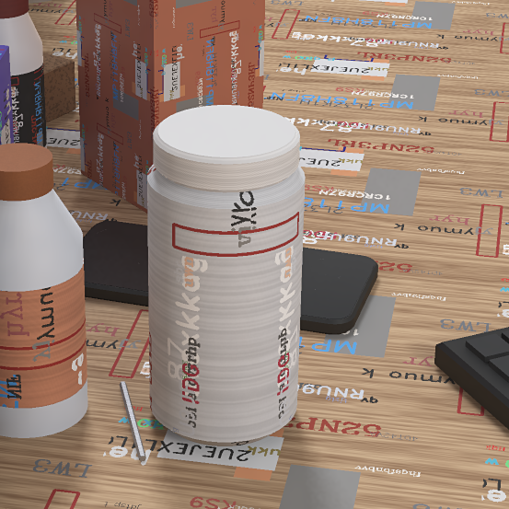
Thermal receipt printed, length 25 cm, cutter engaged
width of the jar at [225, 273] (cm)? 6.3
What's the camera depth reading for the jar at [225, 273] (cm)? 67.1
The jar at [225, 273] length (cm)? 14.2
